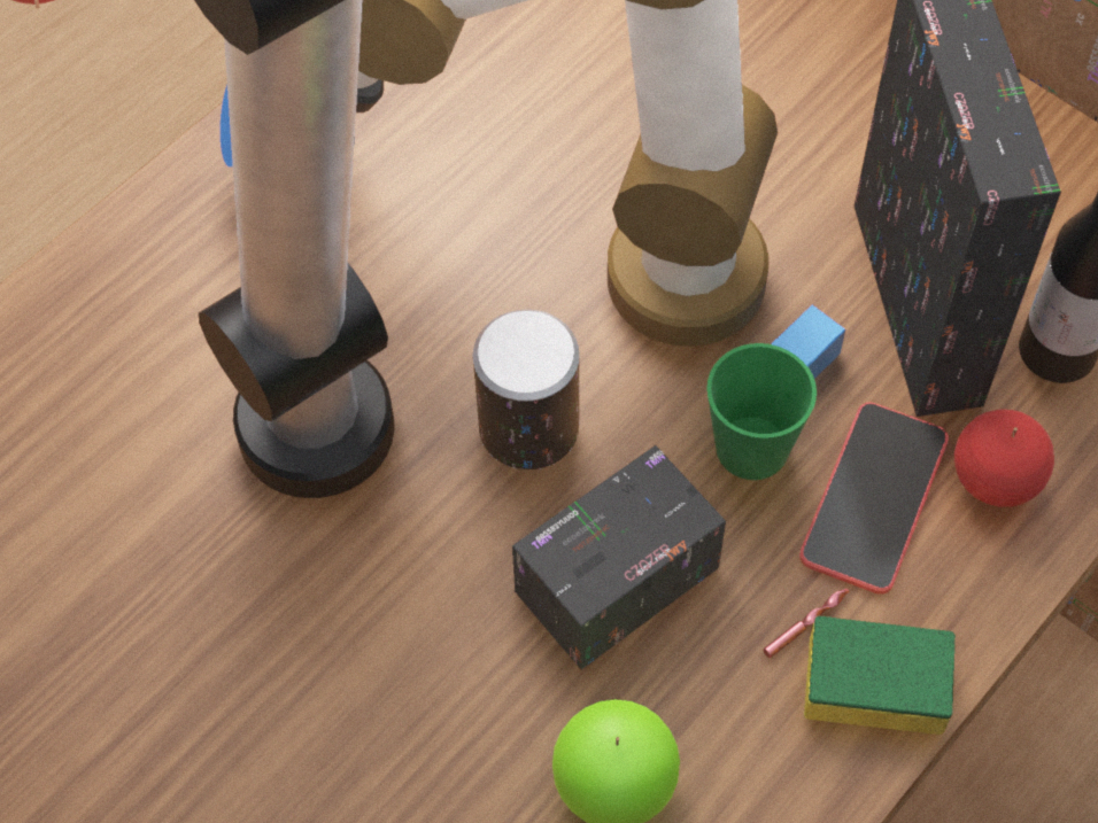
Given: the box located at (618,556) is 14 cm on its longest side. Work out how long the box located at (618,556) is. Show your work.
Actual span ≈ 14.0 cm (given)
There's nothing to calculate: the length is 14.0 cm.
